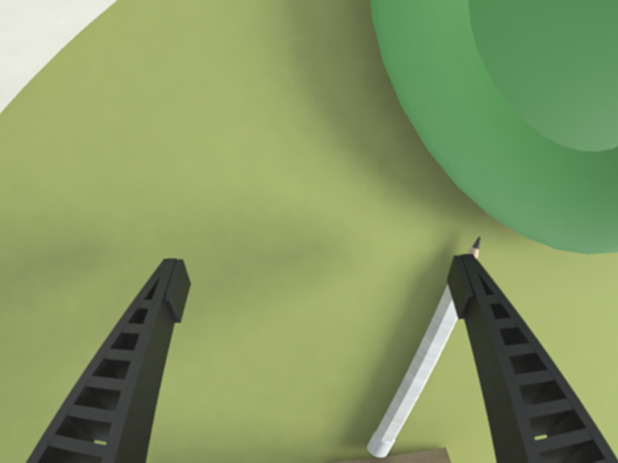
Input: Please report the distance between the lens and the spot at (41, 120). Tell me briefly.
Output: Looks like 14.9 cm.
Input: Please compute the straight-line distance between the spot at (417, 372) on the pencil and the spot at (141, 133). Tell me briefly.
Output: Straight line: 14.4 cm.
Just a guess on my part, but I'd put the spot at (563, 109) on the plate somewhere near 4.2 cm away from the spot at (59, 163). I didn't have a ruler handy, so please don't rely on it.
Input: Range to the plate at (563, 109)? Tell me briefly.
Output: It's 13.6 cm away.
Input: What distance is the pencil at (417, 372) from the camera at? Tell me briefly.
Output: 15.3 cm.
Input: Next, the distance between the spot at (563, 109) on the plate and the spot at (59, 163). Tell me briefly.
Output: Close to 20.9 cm.
